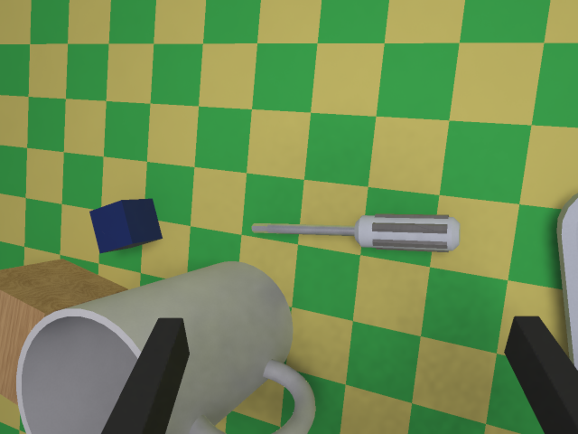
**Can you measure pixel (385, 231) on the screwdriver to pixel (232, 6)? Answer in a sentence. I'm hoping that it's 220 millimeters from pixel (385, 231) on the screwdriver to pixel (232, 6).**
From pixel (385, 231) on the screwdriver to pixel (232, 6) it is 158 millimeters.

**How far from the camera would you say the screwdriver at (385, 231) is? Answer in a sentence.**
Relative to the camera, the screwdriver at (385, 231) sits at a depth of 221 millimeters.

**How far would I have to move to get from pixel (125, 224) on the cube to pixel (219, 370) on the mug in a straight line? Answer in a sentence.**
The straight-line distance between pixel (125, 224) on the cube and pixel (219, 370) on the mug is 120 millimeters.

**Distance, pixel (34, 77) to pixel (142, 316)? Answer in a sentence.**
A string stretched from pixel (34, 77) to pixel (142, 316) would measure 242 millimeters.

